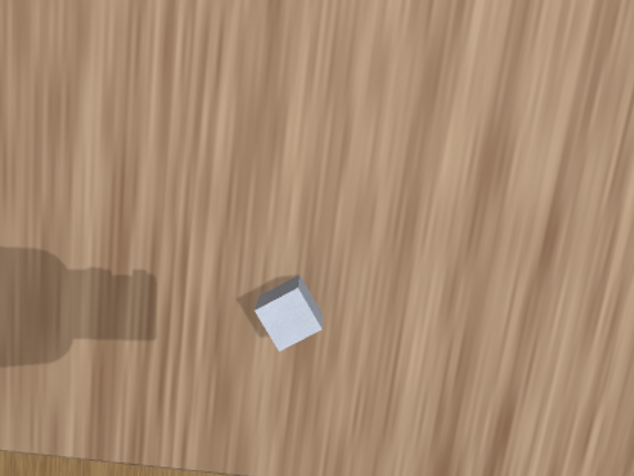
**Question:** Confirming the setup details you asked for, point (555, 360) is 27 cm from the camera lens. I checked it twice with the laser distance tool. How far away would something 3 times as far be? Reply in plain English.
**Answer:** That comes to 81 cm.

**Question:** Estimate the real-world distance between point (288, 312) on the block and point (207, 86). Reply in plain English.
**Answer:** Straight line: 8.5 cm.

